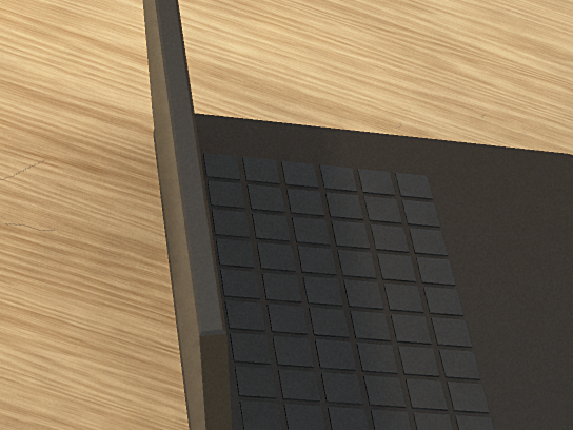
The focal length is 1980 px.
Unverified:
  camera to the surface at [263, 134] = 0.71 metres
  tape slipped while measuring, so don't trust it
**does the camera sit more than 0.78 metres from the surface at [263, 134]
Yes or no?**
yes

